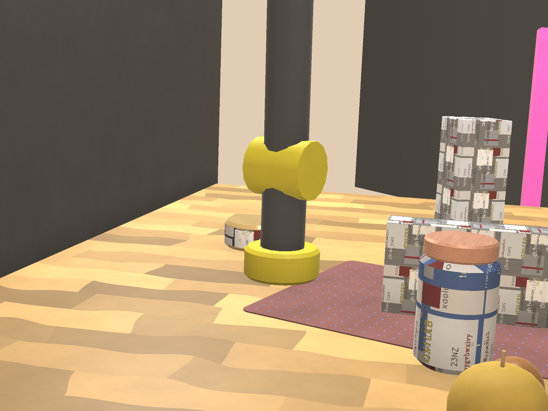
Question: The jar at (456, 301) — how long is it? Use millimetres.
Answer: 114 mm.

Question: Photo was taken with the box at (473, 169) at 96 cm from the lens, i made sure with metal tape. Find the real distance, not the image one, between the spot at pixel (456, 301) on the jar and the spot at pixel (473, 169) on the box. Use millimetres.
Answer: 427 mm.

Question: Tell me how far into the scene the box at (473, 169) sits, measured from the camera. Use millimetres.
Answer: 960 mm.

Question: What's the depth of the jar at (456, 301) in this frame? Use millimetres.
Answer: 563 mm.

